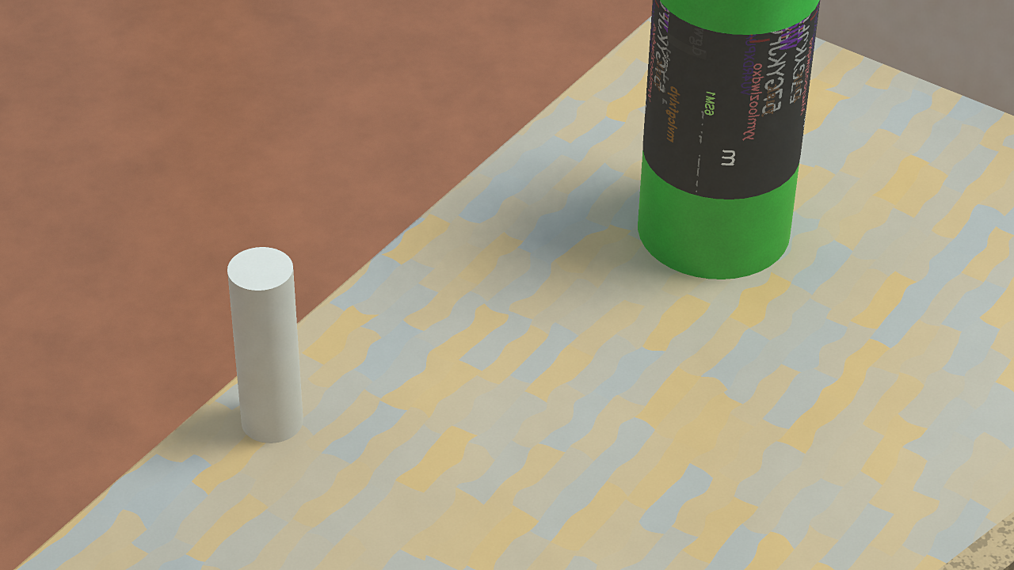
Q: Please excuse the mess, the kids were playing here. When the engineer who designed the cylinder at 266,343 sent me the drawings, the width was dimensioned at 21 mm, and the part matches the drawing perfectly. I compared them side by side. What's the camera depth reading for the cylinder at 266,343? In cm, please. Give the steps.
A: Real size = 2.1 cm (given)
Endpoints: (235, 347), (297, 342)
Size in the image = √((297 - 235)² + (347 - 342)²) = 62 px
Focal length ≈ 2290 px
Distance = focal length · real size / size in the image = 2290 · 2.1 / 62 = 77.6 cm
